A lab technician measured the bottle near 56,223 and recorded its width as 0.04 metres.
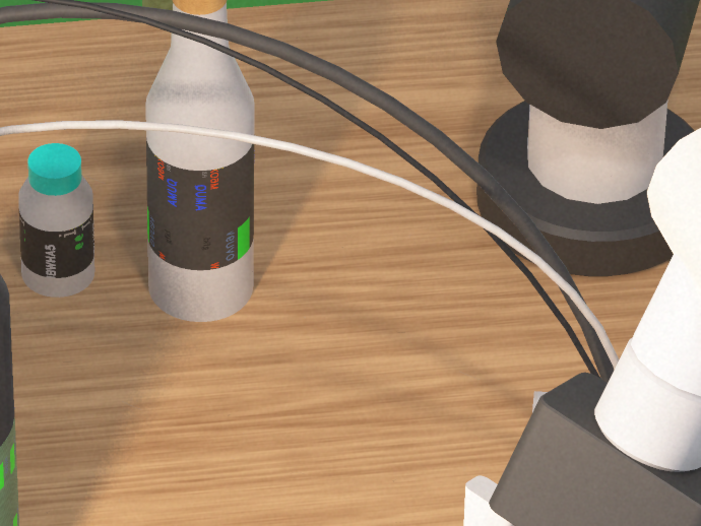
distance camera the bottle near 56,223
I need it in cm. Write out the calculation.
True size = 4.0 cm (given)
Endpoints: (19, 221), (92, 219)
Size in pixels = sqrt((92 - 19)^2 + (221 - 219)^2) = 73 px
Focal length ≈ 4510 px
Depth = focal length * true size / size in pixels = 4510 * 4.0 / 73 = 247.1 cm
